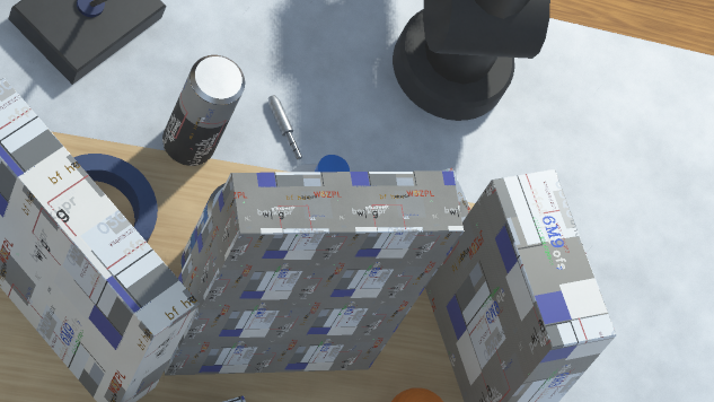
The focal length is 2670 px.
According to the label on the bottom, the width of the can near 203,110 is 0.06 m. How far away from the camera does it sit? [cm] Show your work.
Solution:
Actual span = 6.0 cm (given)
Endpoints: (178, 98), (228, 122)
Apparent span = √((228 - 178)² + (122 - 98)²) = 55 px
Distance = focal length · actual span / apparent span = 2670 · 6.0 / 55 = 291.3 cm
